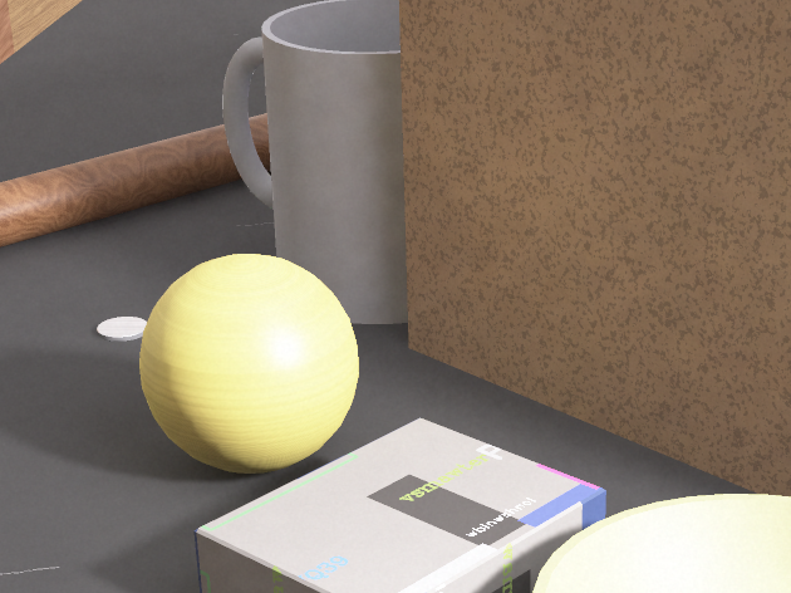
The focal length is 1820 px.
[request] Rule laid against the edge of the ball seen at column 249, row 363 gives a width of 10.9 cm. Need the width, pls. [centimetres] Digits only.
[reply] 10.9
